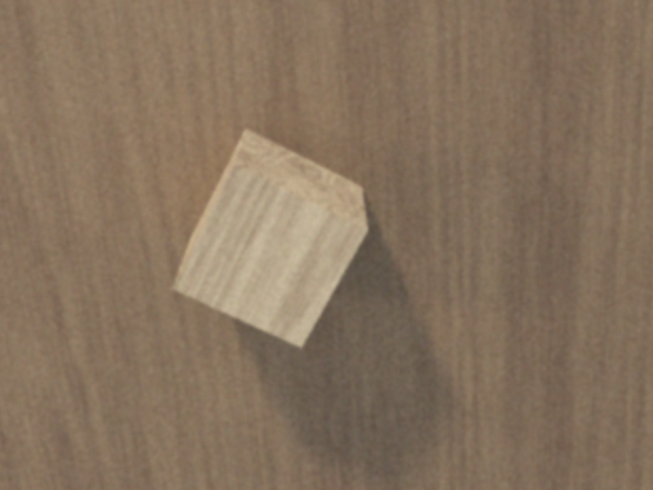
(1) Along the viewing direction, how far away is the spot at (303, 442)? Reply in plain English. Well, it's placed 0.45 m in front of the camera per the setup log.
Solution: Based on your figure, 0.45 m.
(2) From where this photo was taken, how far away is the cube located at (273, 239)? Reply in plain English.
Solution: That's 0.354 m.
